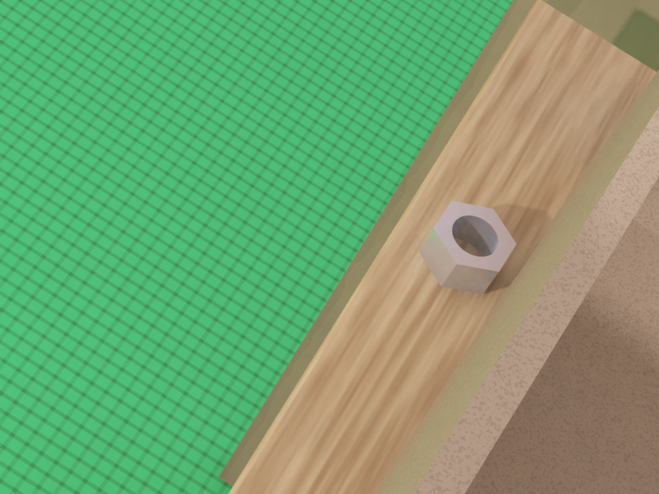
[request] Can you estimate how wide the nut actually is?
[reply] I'd put it at 3.2 cm.
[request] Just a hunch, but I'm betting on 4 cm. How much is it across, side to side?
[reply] Around 3.2 cm across.
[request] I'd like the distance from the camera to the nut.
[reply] The depth is 87 cm.
